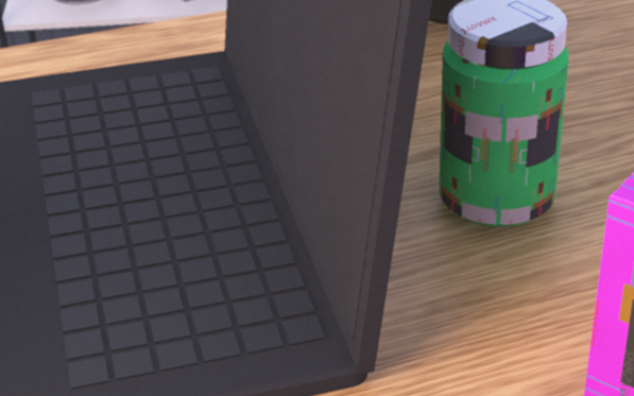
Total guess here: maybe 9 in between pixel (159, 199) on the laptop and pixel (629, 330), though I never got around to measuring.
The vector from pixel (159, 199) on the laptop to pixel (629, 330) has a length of 11 in.
